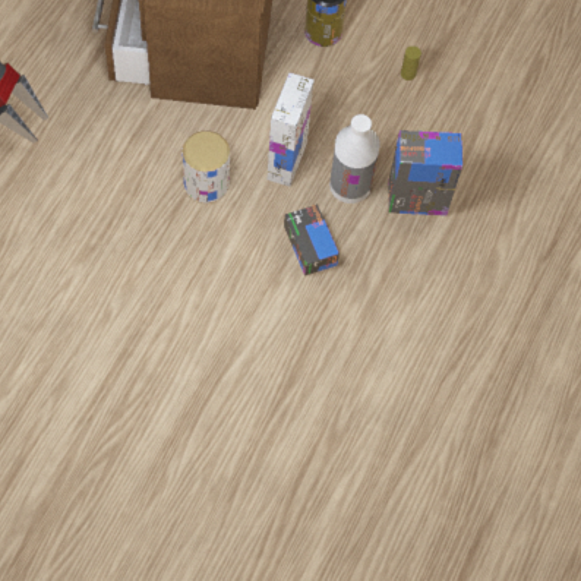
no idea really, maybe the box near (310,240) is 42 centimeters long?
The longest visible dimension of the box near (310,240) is 10 centimeters.
